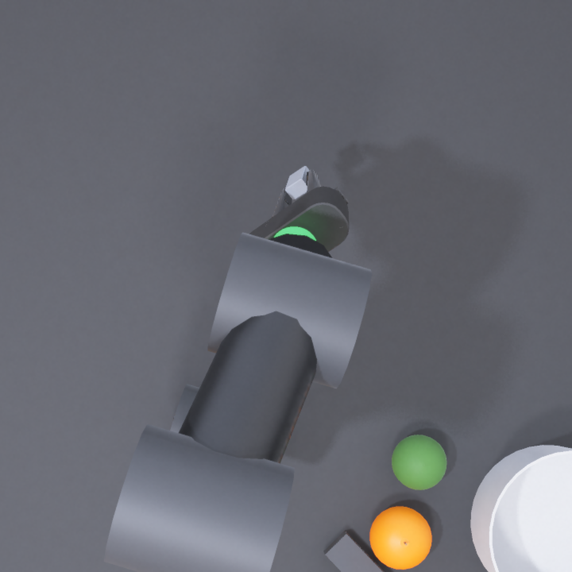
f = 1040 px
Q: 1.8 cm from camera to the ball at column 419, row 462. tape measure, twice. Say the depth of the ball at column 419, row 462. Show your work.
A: 1.8 cm can't be right, so I'll go by the picture.
Real size ≈ 6.4 cm
Opposite edges: (394, 450), (443, 474)
Size in pixels = sqrt((443 - 394)^2 + (474 - 450)^2) = 55 px
Distance from the camera = focal length * real size / size in pixels = 1040 * 6.4 / 55 = 121.0 cm
